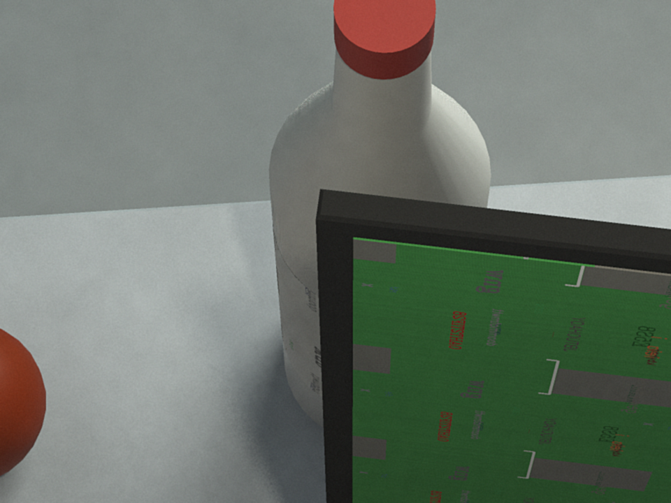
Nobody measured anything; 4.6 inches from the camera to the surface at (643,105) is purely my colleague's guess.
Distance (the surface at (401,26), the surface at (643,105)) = 53.9 inches
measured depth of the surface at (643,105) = 77.5 inches
